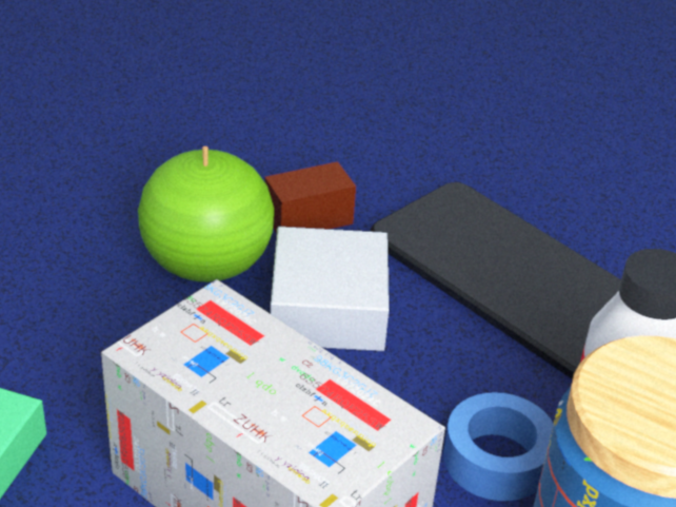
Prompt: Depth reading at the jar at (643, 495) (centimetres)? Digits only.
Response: 44.6

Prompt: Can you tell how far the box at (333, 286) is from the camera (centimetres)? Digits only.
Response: 63.6

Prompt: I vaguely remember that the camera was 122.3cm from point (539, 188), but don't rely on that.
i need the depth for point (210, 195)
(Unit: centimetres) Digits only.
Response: 63.6

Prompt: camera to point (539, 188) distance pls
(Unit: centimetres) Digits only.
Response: 76.2

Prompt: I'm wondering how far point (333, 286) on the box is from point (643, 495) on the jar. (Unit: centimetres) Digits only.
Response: 23

